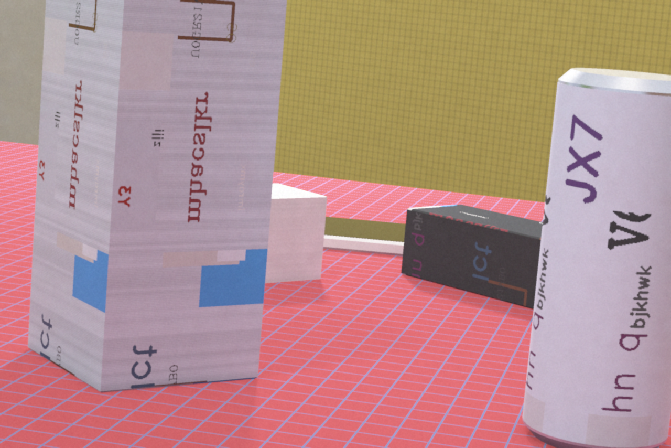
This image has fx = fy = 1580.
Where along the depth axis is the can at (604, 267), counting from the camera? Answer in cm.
roughly 54.6 centimeters
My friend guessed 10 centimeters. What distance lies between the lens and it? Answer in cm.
roughly 54.6 centimeters
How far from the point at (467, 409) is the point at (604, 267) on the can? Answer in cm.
roughly 9.3 centimeters
